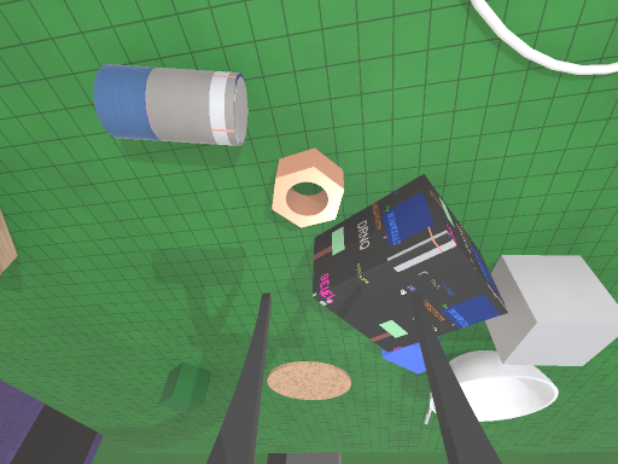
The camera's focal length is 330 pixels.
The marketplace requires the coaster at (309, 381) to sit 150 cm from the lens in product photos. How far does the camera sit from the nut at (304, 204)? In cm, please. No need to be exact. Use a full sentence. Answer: In camera coordinates, the nut at (304, 204) has a depth of 21 cm.
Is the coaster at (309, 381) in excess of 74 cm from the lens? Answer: no
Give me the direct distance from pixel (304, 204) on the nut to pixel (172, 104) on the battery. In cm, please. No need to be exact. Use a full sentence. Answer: From pixel (304, 204) on the nut to pixel (172, 104) on the battery it is 9 cm.
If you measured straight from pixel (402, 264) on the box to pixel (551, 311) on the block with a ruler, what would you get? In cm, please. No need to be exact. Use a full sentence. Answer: Taking depth into account, pixel (402, 264) on the box and pixel (551, 311) on the block are 11 cm apart.
